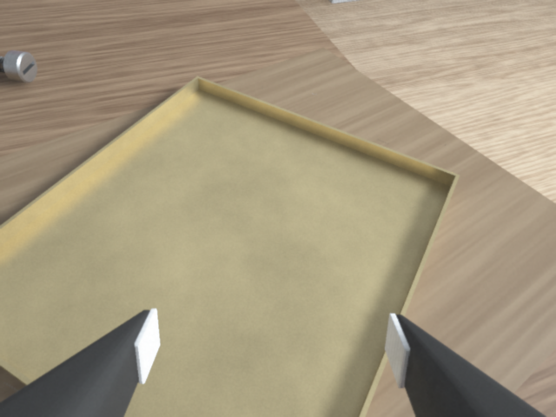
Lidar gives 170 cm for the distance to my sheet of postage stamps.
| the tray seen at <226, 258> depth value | 22.8 cm |
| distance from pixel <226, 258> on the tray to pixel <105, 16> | 31 cm |
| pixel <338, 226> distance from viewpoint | 24.7 cm |
